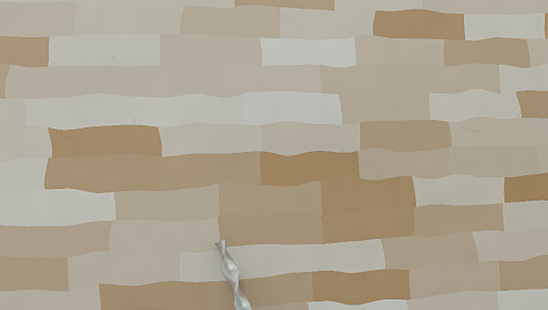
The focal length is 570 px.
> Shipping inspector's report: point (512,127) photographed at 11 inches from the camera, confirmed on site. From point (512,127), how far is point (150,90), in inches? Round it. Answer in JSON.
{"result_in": 7}
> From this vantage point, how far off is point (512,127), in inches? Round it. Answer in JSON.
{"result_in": 11}
